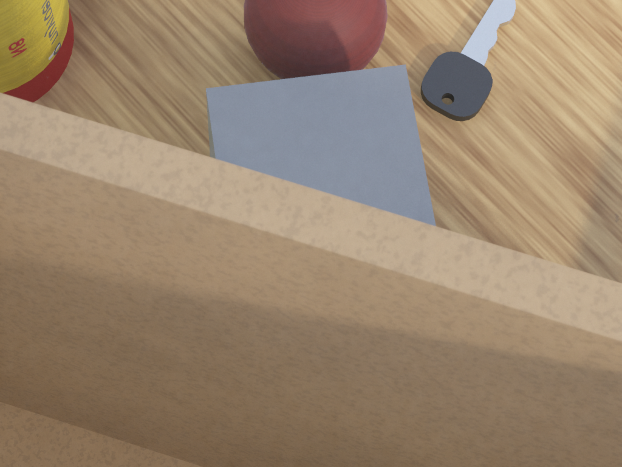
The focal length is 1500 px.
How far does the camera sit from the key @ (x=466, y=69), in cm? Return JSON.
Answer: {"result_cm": 47.7}
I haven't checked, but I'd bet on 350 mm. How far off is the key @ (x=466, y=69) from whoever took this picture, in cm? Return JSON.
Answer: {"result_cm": 47.7}
